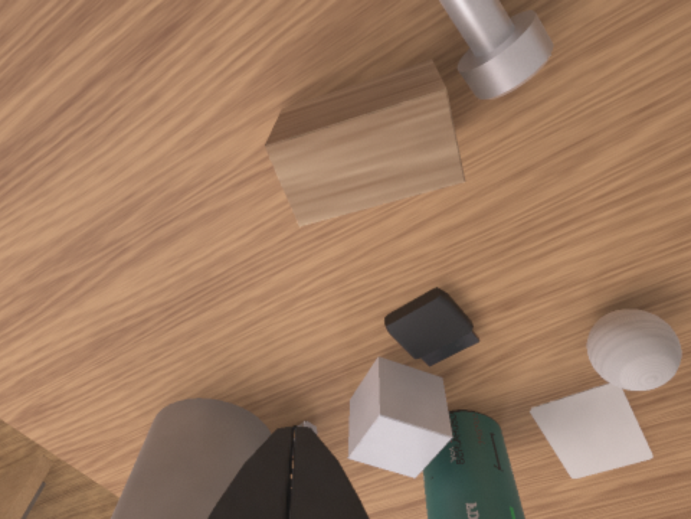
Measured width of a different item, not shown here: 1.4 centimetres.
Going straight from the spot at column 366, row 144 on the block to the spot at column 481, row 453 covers 20 centimetres.
